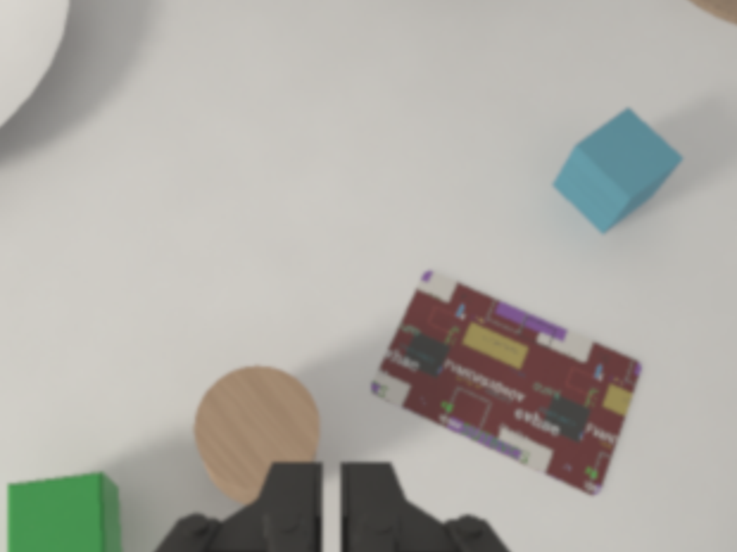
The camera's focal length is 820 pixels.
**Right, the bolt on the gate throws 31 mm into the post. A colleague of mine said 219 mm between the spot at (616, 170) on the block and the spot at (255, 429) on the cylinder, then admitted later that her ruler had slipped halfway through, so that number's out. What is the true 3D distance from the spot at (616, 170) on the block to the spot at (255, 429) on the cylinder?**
Around 161 mm, point to point.

